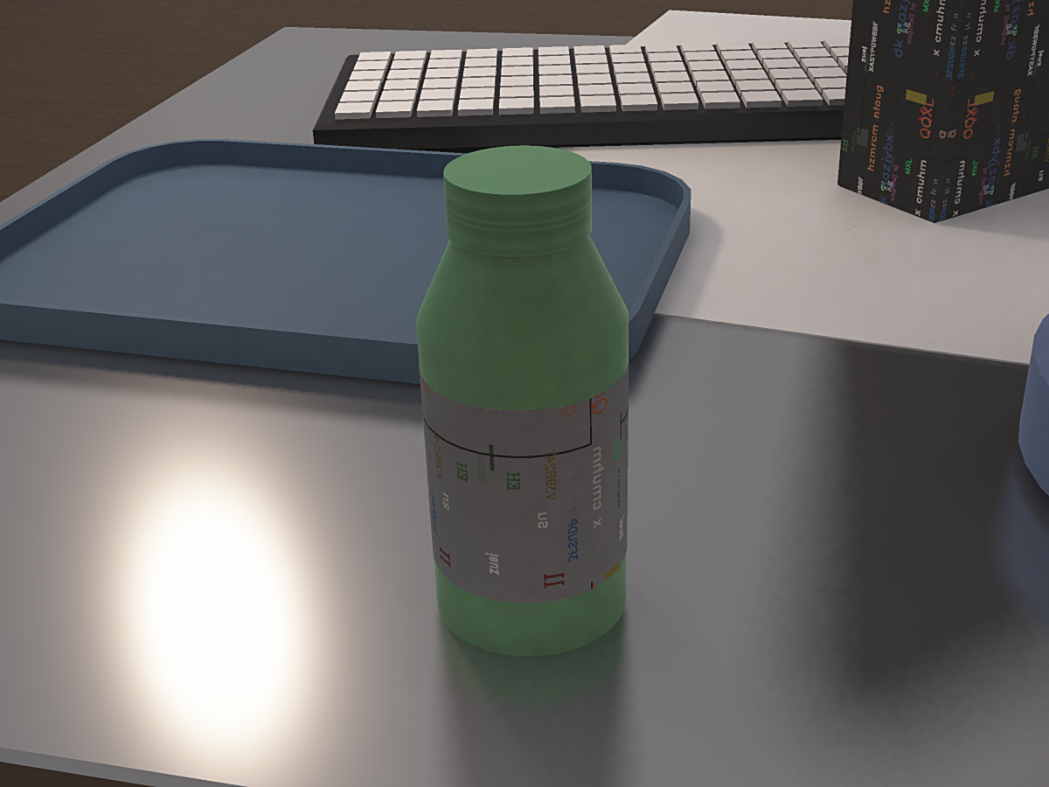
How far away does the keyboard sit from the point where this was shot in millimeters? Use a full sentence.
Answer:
Along the camera's viewing axis, the keyboard is 631 millimetres out.
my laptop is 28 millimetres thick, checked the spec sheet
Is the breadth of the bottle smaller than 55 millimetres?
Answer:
Yes.
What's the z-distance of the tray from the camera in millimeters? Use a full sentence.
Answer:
The distance between the lens and the tray is 507 millimetres.
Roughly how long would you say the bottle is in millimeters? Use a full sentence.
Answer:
The longest visible dimension of the bottle is 113 millimetres.
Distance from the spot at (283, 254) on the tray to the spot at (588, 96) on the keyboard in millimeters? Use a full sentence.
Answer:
Going straight from the spot at (588, 96) on the keyboard to the spot at (283, 254) on the tray covers 194 millimetres.
